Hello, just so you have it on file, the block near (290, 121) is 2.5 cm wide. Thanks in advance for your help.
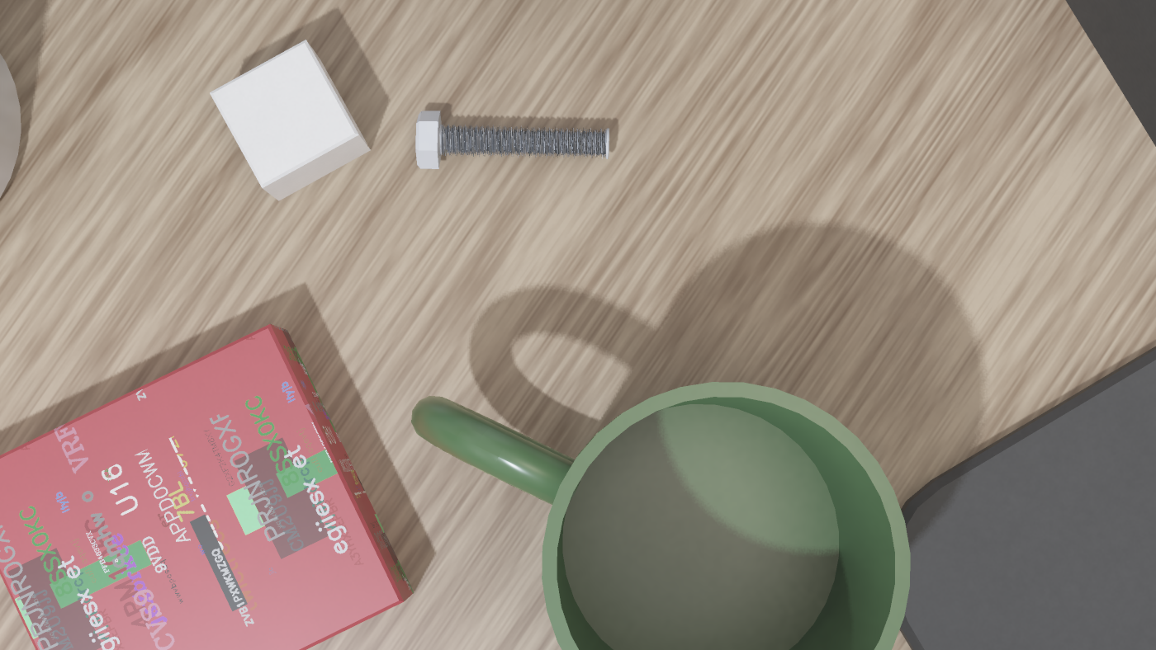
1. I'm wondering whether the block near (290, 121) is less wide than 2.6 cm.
Yes
